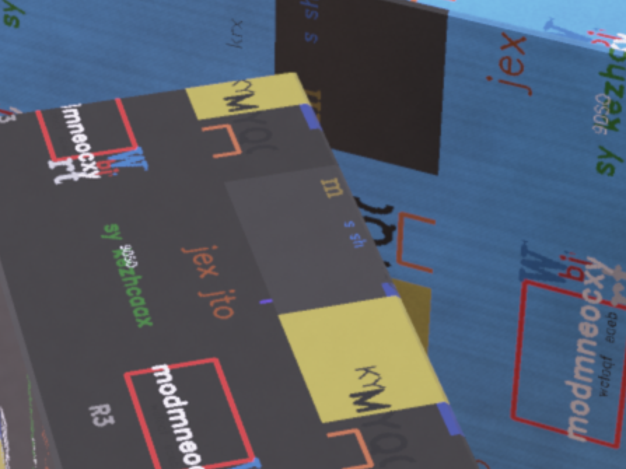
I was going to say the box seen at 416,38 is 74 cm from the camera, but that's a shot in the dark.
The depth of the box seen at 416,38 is 55 cm.
